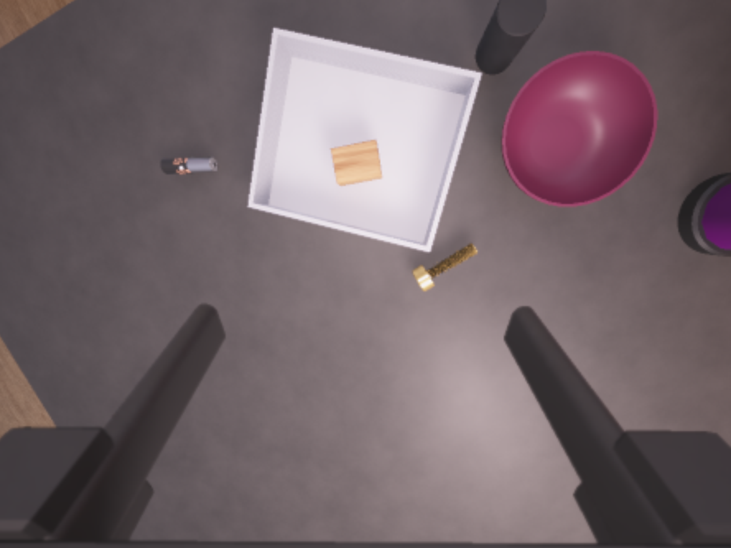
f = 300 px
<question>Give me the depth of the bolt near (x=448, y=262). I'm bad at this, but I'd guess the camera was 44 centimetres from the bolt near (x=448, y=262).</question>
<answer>about 35.4 centimetres</answer>
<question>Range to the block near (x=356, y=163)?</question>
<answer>about 33.2 centimetres</answer>
